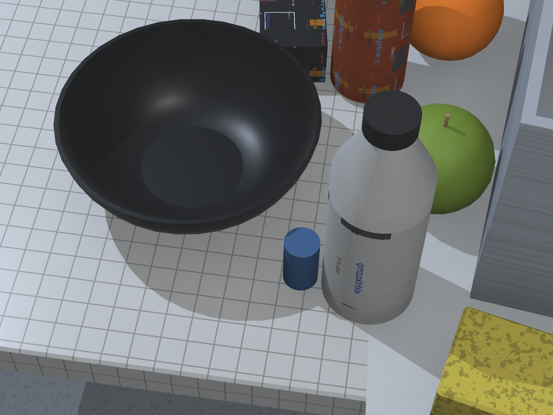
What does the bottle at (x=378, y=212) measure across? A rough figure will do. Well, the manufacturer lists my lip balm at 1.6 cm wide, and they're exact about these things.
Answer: around 6 cm
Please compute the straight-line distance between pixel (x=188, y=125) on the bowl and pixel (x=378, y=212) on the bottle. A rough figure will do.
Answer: around 22 cm
